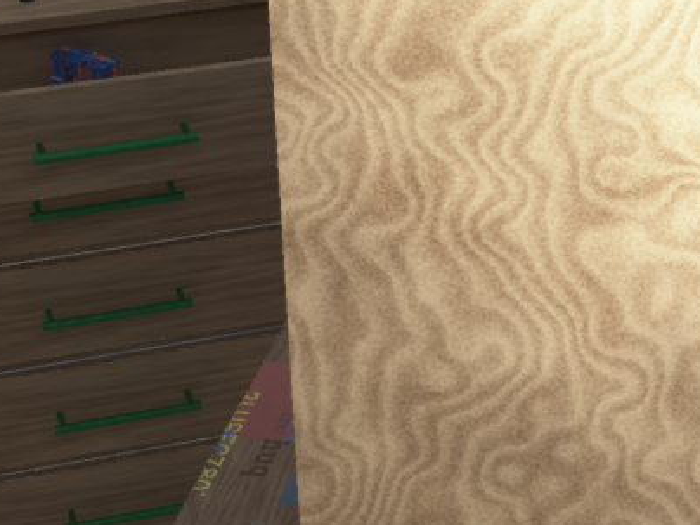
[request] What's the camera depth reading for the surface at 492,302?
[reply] ~89.7 centimeters
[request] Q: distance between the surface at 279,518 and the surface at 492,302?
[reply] ~43.7 centimeters
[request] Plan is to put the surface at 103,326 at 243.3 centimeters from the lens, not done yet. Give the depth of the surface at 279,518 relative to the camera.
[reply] ~130.4 centimeters
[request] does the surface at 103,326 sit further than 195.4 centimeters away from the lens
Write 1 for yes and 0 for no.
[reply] 1
